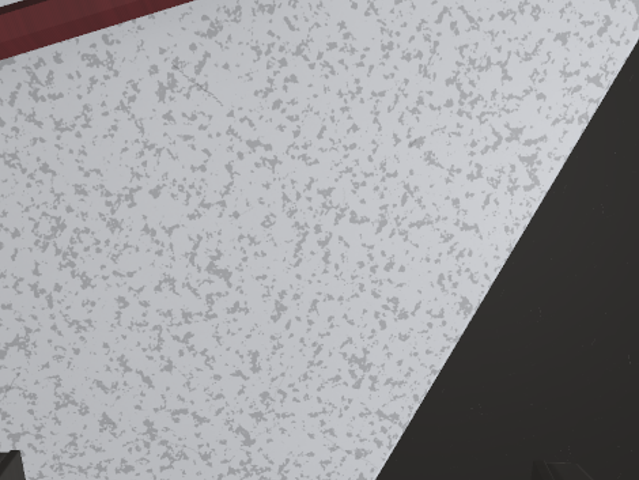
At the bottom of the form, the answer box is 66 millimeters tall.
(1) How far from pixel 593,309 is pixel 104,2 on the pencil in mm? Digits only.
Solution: 1261
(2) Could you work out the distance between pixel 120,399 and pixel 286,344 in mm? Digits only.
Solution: 48
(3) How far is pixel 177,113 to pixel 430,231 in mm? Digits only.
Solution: 74
